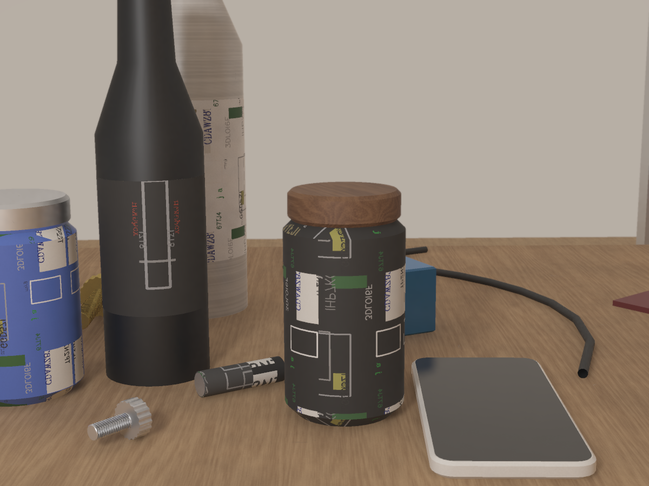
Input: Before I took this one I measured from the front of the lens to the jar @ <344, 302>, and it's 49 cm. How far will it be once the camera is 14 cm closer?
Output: 35 cm
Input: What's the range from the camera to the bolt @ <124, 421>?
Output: 48.7 cm
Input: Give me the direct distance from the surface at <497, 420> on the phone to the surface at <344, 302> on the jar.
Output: 9.4 cm
